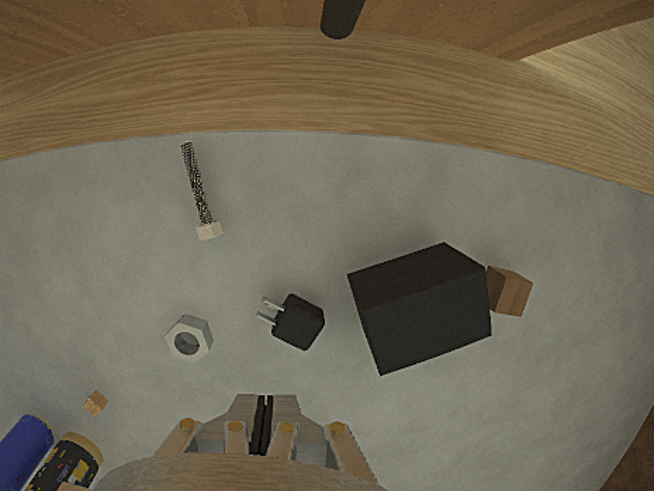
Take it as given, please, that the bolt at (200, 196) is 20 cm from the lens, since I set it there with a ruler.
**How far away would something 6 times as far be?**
Going by the figure you gave, it's 120 cm.

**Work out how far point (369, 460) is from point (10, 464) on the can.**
Straight line: 35.1 cm.

